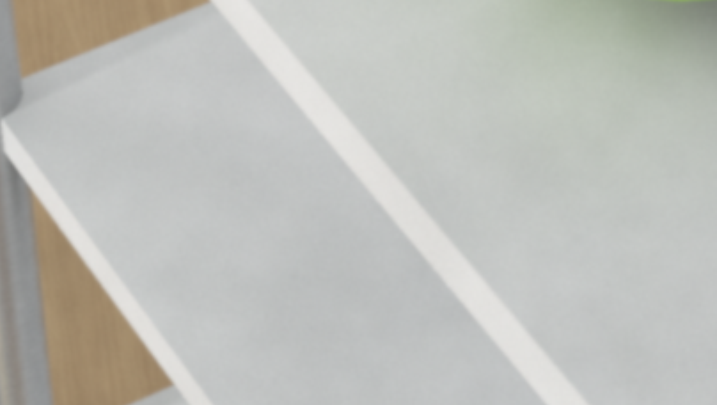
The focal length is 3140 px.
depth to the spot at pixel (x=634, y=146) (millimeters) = 532
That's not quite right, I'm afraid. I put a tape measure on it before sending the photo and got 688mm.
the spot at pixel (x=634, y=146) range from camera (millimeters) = 688
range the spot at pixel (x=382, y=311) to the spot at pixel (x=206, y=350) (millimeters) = 51
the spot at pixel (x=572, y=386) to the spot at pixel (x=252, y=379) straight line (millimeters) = 236
